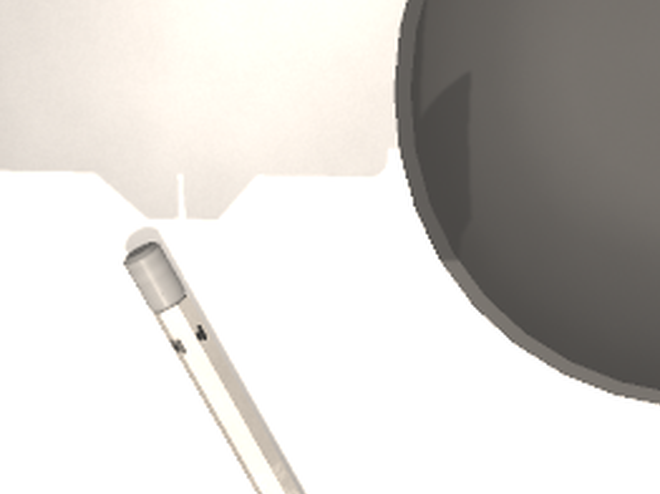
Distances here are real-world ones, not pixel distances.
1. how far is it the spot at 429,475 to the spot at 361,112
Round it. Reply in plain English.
It's about 0.09 meters.
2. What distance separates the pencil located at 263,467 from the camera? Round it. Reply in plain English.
About 0.25 meters.
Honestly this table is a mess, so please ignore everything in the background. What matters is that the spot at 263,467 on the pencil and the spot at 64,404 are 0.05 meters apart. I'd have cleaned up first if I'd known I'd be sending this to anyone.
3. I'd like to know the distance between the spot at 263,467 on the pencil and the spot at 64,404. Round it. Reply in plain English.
0.05 meters
